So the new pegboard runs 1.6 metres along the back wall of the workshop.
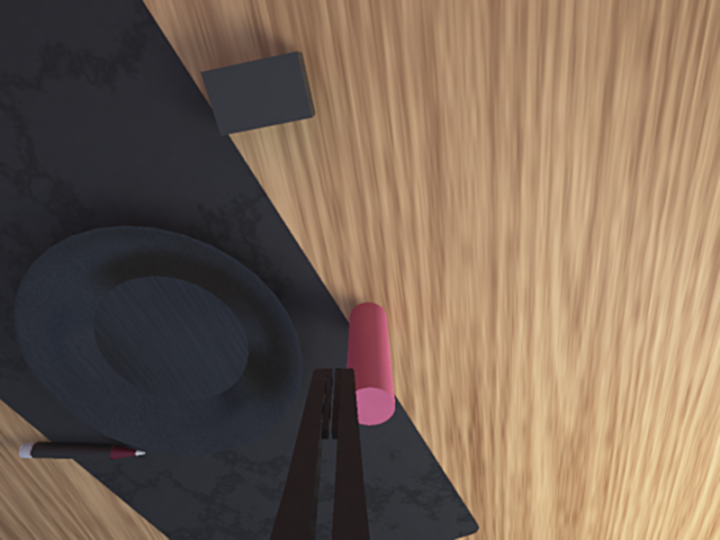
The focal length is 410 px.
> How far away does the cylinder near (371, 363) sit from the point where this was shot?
0.235 metres
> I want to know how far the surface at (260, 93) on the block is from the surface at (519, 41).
0.142 metres
